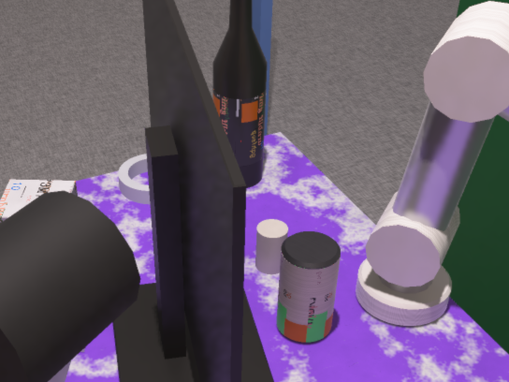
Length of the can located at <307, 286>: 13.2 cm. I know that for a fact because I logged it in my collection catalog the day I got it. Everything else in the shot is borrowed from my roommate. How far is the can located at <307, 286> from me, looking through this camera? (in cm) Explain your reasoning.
Real span ≈ 13.2 cm (from the question)
Edges: (304, 342), (312, 231)
Span in pixels = sqrt((312 - 304)^2 + (342 - 231)^2) = 111 px
Focal length ≈ 760 px
Distance = focal length * real span / span in pixels = 760 * 13.2 / 111 = 90.4 cm
